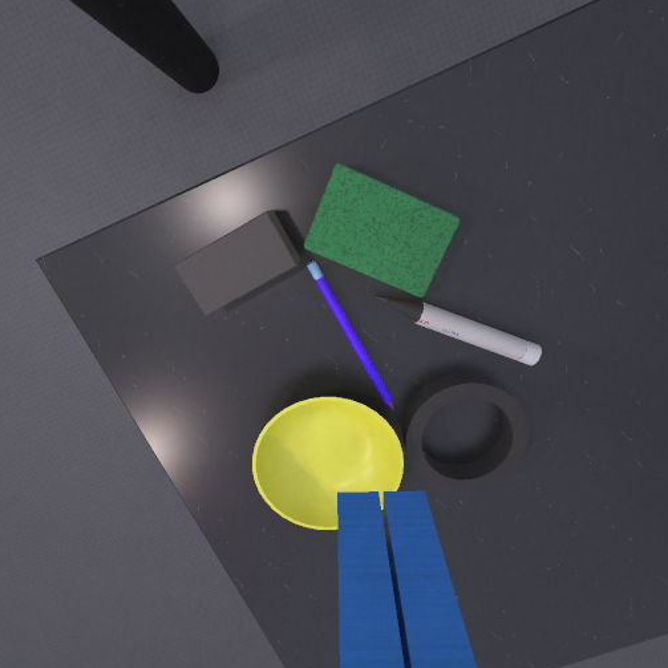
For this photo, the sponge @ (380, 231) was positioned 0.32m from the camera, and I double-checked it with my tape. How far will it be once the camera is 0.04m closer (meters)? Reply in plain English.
Going by the figure you gave, it's 0.28m.

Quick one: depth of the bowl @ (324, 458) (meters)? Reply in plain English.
Depth: 0.408m.

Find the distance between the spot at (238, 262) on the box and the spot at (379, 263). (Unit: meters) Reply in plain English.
It comes to 0.098m.

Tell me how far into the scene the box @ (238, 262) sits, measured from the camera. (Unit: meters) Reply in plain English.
The depth is 0.325m.

